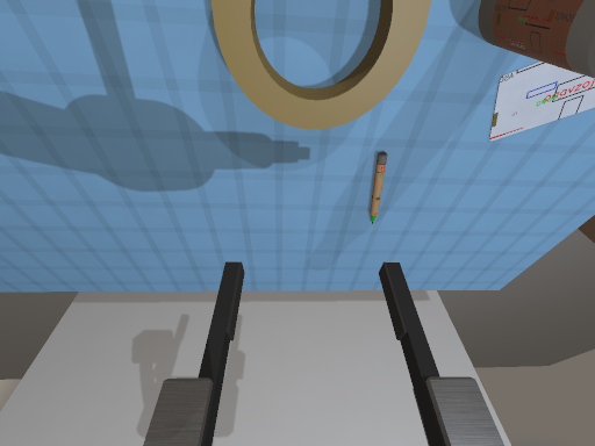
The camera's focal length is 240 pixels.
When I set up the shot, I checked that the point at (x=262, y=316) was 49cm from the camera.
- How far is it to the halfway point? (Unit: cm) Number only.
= 24.5
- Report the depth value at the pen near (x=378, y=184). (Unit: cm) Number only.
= 21.7
